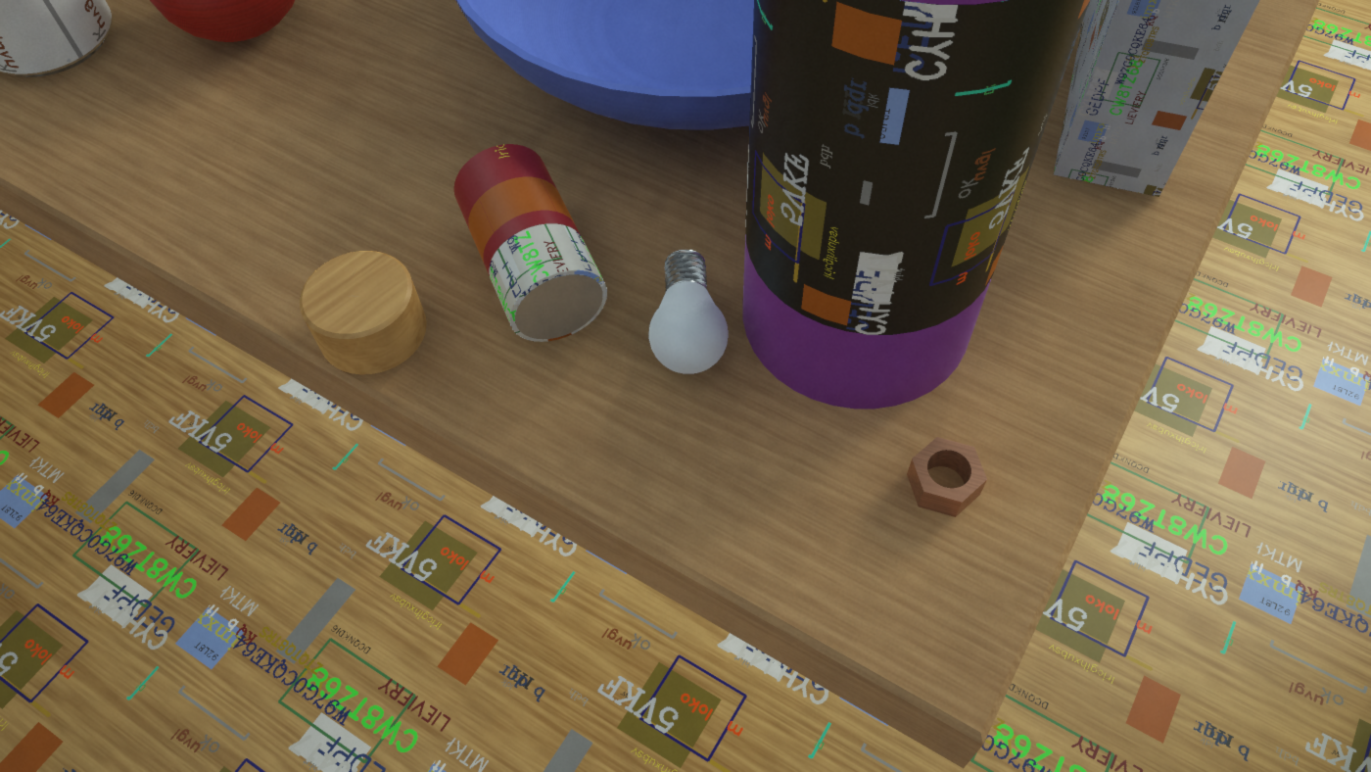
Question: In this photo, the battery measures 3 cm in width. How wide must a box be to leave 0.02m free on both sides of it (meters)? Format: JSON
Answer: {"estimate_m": 0.07}

